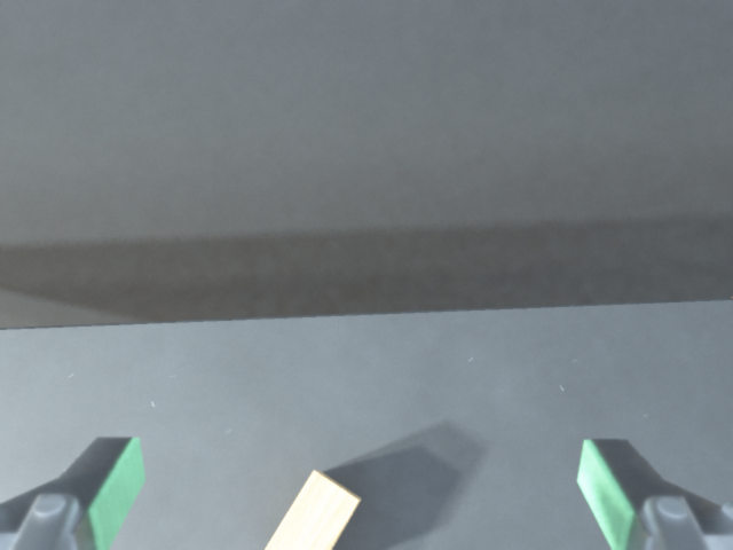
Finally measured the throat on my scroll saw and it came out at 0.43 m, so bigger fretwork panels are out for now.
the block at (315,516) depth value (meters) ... 0.285
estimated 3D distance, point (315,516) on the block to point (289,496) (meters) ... 0.044
